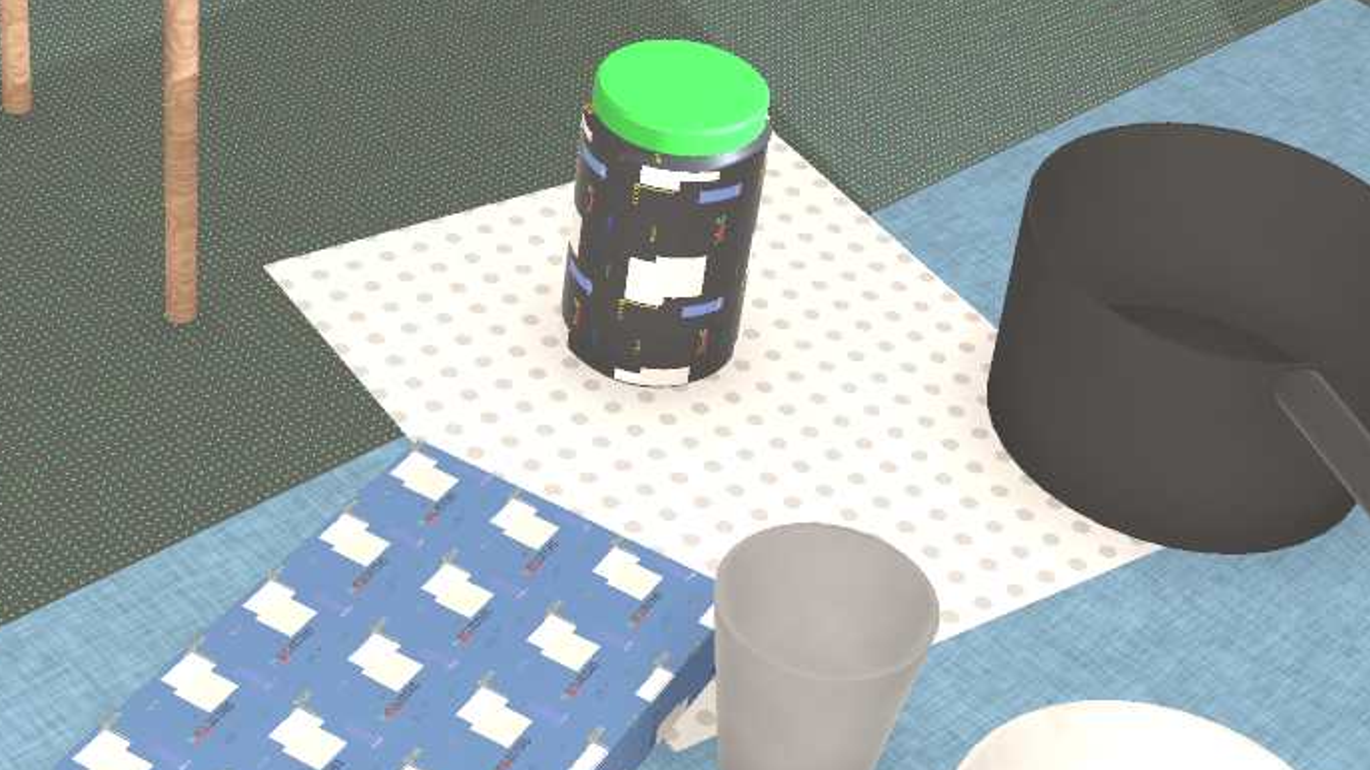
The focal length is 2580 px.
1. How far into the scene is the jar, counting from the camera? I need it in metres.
about 1.188 meters
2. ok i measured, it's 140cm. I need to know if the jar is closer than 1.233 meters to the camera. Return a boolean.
false
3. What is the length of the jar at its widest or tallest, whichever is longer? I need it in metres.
about 0.195 meters
